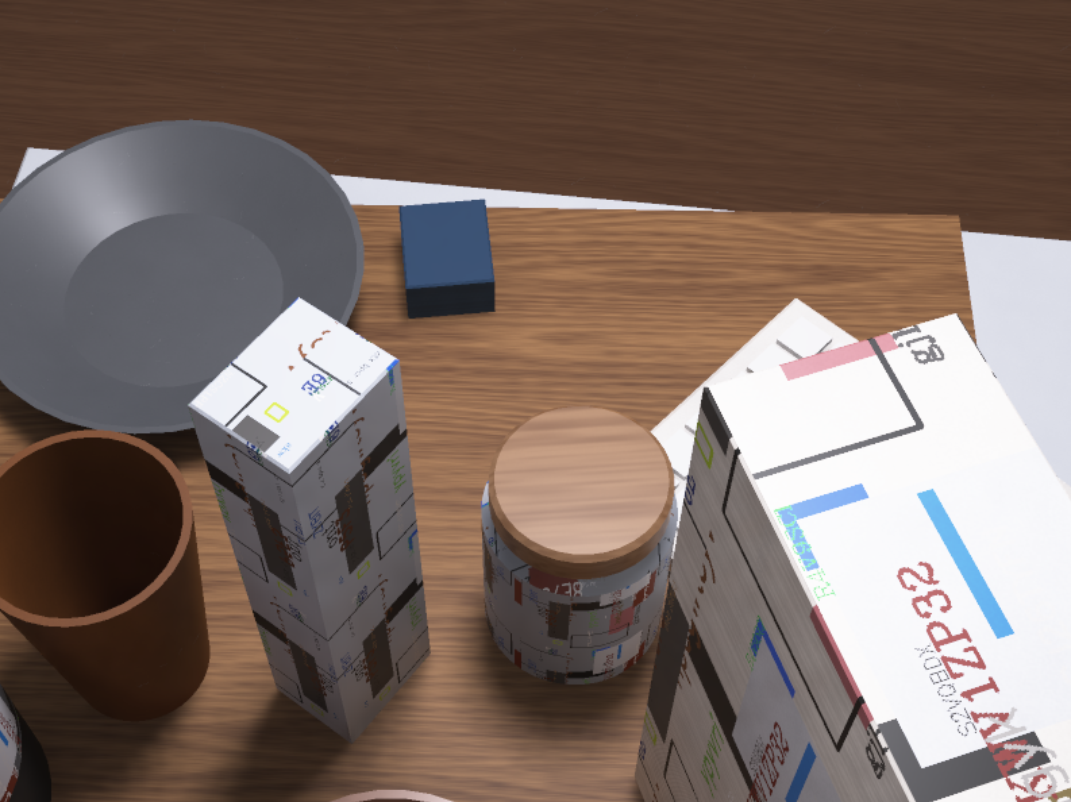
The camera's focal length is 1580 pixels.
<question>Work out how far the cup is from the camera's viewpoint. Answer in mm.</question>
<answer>580</answer>
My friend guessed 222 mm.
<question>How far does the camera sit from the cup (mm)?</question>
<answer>580</answer>
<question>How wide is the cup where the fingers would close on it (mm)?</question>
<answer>70</answer>
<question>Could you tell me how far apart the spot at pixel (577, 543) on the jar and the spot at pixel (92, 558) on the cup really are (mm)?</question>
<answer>186</answer>
